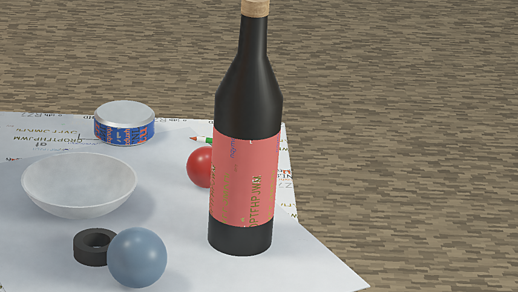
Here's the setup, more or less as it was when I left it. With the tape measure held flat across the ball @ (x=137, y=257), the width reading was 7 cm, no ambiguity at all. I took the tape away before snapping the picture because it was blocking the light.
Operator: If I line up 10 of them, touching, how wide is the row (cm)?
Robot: 70 cm
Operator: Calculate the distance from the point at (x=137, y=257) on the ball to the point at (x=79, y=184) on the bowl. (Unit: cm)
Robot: ~27 cm
